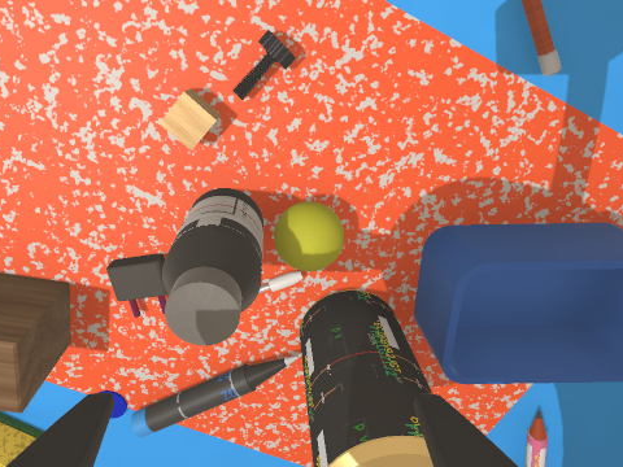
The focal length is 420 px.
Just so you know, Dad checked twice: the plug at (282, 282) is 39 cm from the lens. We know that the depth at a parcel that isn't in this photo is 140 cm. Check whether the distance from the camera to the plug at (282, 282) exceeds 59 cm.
No.

